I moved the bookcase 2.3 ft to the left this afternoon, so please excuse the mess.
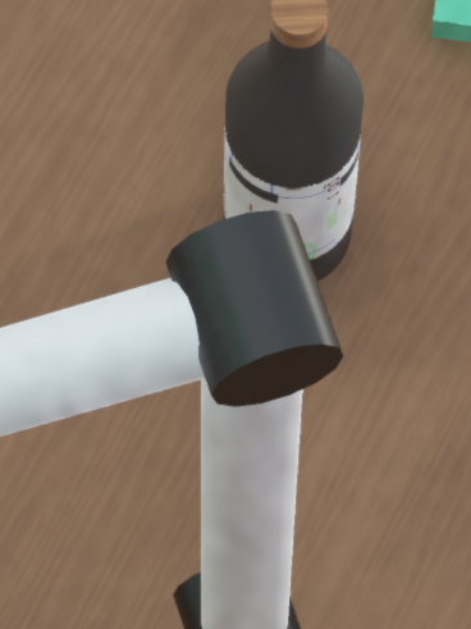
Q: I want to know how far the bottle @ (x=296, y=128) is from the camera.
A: 7.5 ft
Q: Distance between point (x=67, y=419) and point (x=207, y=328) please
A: 2.2 ft
